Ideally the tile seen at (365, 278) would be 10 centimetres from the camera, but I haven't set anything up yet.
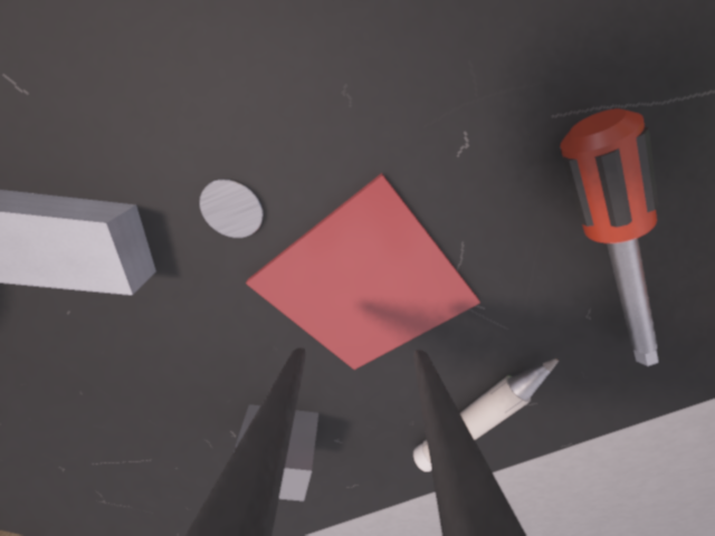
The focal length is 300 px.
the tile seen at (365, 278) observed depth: 12 centimetres
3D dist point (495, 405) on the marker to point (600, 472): 259 centimetres
